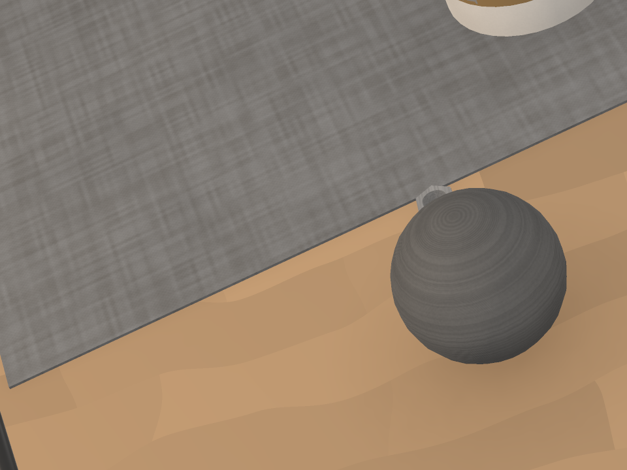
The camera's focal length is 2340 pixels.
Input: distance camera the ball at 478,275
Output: 72.5 cm
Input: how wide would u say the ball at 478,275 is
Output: 5.6 cm
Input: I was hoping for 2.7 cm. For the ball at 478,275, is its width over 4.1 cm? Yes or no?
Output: yes
